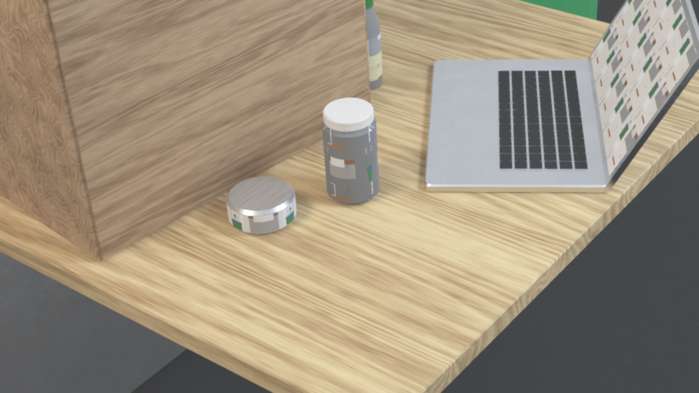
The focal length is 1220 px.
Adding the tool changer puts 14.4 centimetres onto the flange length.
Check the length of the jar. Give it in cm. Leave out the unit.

13

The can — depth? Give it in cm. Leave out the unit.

149

